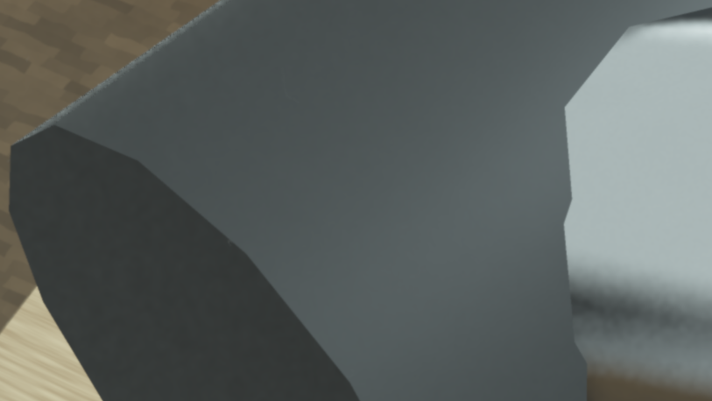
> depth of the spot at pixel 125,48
213.8 centimeters
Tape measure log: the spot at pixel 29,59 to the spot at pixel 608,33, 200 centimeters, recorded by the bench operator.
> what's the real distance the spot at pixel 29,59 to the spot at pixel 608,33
200 centimeters
